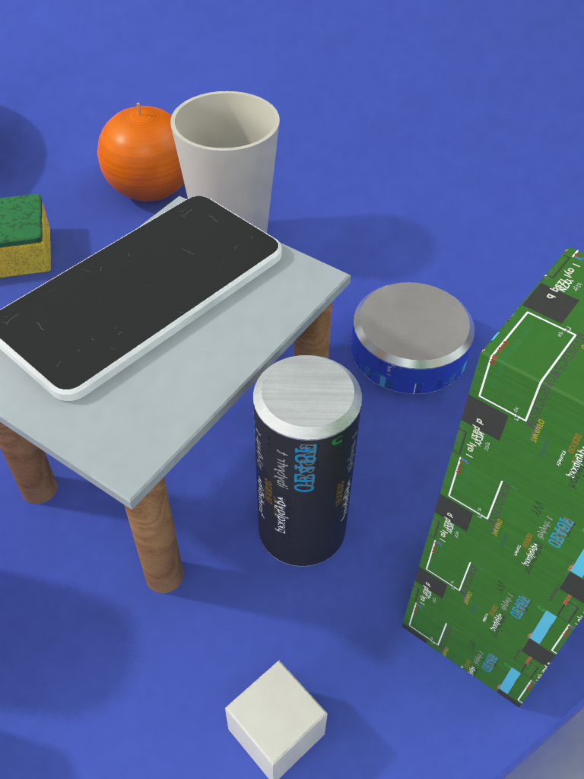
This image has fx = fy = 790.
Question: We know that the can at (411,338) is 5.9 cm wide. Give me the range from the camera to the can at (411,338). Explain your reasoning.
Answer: Physical size ≈ 5.9 cm (as stated)
Edges: (352, 331), (471, 345)
Size in the image = √((471 - 352)² + (345 - 331)²) = 120 px
Distance = focal length · physical size / size in the image = 790 · 5.9 / 120 = 38.8 cm
